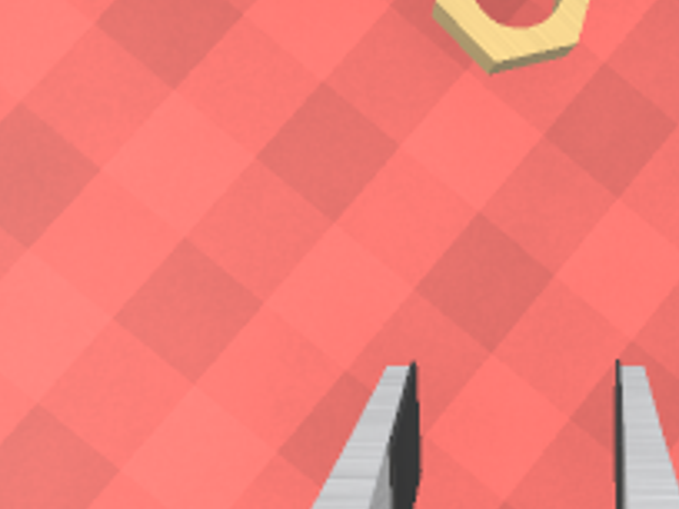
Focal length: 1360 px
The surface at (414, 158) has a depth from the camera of 18.4 centimeters.
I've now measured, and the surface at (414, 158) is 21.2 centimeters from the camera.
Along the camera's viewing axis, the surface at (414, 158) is 21.2 centimeters out.
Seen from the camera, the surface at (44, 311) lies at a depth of 21.2 centimeters.
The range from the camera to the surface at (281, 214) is 21.2 centimeters.
